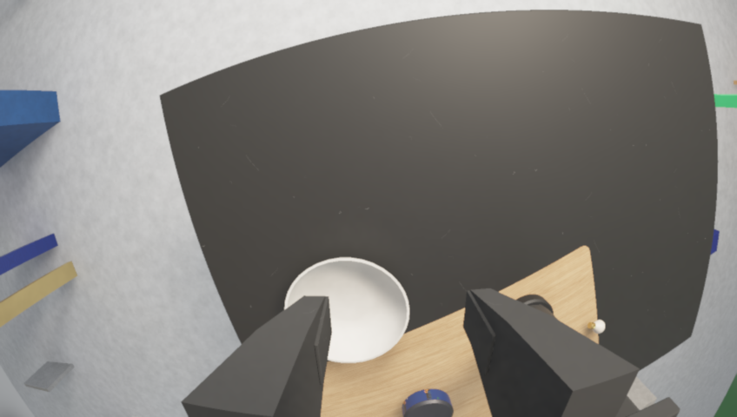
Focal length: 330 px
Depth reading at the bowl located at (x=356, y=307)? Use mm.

I'd say 440 mm.

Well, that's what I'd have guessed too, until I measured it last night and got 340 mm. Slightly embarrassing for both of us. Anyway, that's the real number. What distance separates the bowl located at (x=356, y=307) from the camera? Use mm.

340 mm from the camera.

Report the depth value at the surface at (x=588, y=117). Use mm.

301 mm from the camera.

